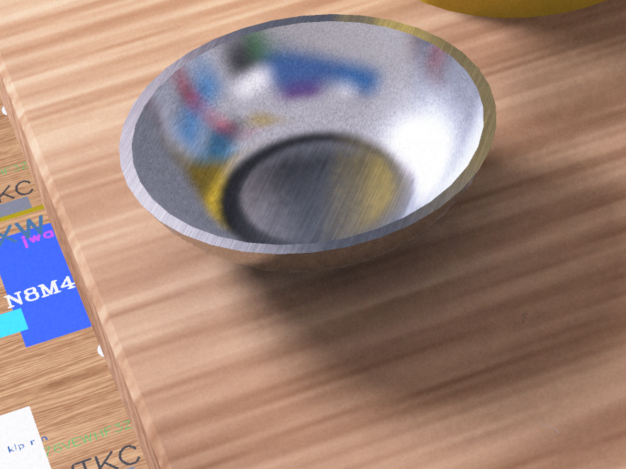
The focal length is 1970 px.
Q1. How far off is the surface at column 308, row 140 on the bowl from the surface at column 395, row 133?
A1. about 0.9 inches

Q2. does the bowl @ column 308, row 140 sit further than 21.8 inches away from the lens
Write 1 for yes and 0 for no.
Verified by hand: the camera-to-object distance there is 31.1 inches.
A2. 1

